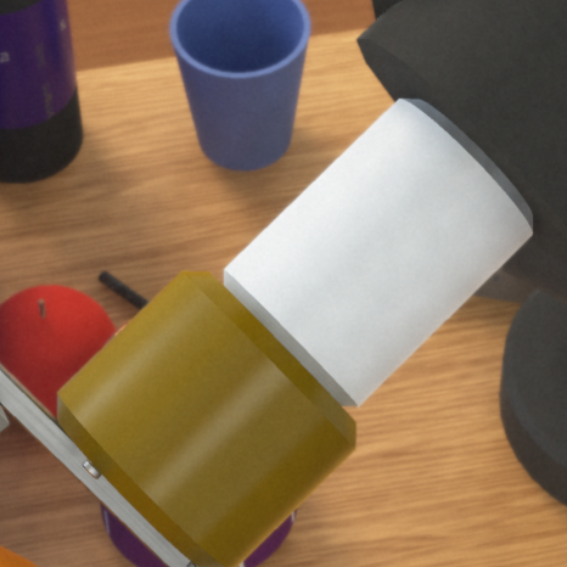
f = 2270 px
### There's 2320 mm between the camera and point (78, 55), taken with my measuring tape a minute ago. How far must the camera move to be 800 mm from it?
1520 mm

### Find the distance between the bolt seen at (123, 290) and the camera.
1051 mm

